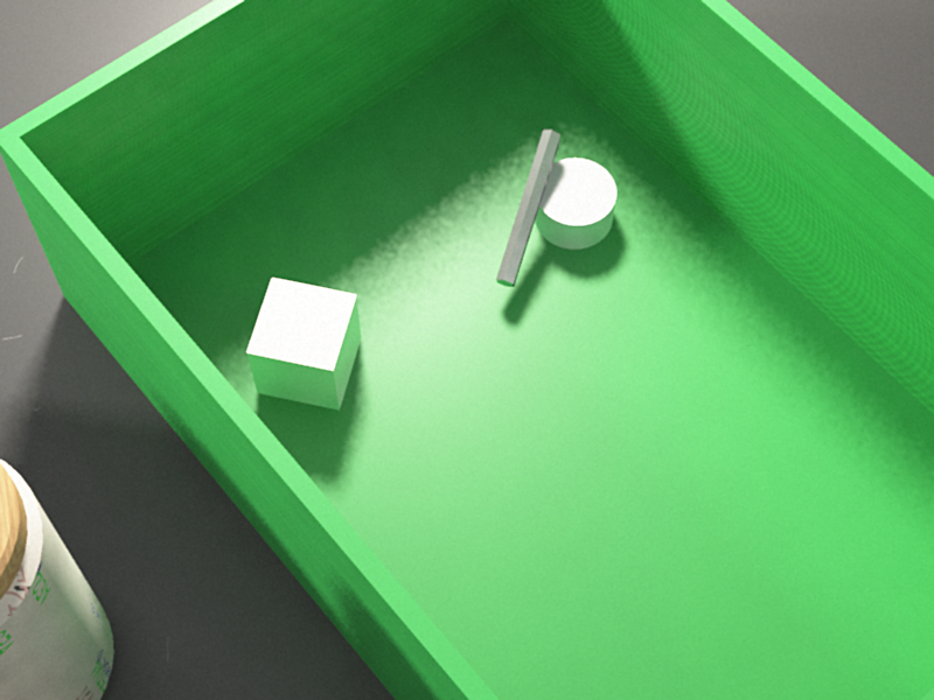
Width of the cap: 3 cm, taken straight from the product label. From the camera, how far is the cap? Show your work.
Real span ≈ 3.0 cm (given)
Edge pixels: (544, 194), (612, 215)
Span in the image = √((612 - 544)² + (215 - 194)²) = 71 px
Focal length ≈ 1570 px
Distance from the camera = focal length · real span / span in the image = 1570 · 3.0 / 71 = 66.3 cm
